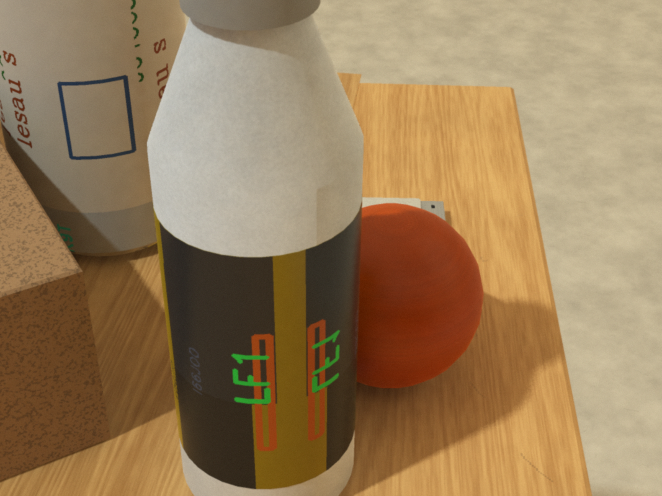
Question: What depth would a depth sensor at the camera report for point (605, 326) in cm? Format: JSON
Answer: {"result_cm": 142}

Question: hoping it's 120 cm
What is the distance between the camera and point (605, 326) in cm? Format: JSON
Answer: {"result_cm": 142}

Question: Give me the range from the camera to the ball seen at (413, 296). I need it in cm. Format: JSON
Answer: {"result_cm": 29.7}

